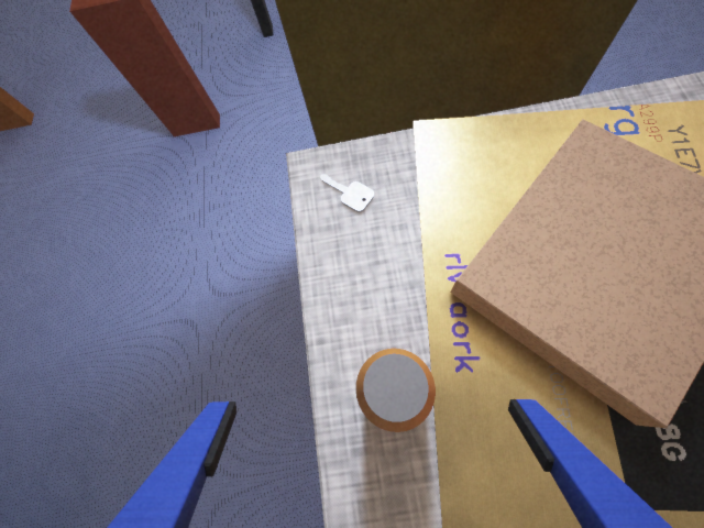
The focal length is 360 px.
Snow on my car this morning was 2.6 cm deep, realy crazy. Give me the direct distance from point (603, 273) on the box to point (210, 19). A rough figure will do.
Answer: 209 cm
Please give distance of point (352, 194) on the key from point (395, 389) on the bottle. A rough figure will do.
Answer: 19 cm
